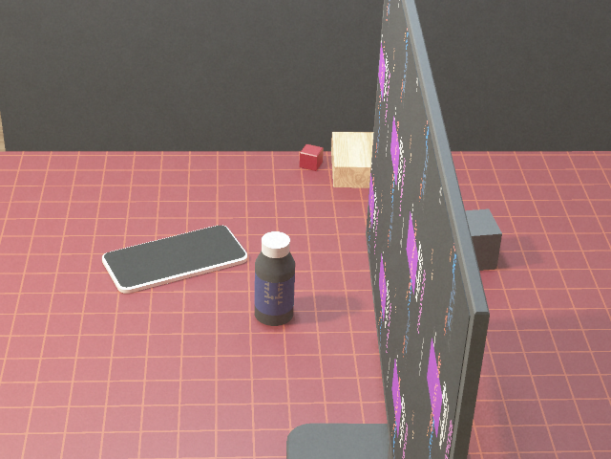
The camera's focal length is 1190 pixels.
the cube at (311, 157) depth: 1.55 meters
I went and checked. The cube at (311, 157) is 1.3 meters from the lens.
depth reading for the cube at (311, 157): 1.3 meters
